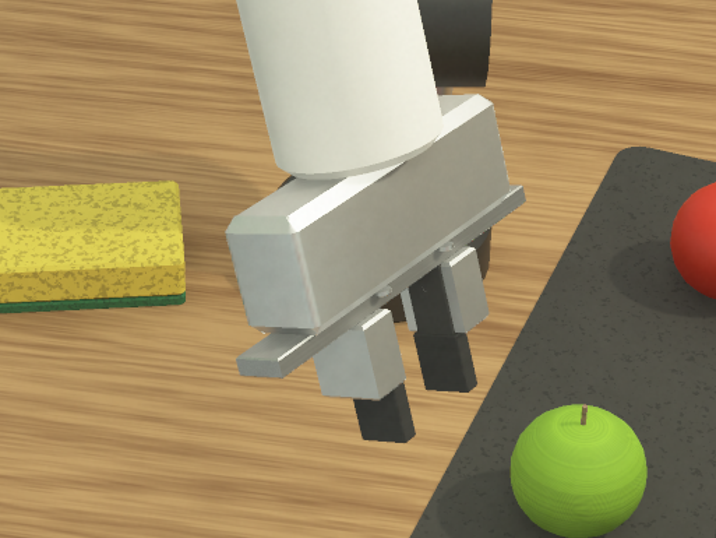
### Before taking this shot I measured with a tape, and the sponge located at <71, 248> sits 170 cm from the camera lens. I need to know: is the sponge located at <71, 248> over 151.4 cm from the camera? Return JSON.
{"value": true}

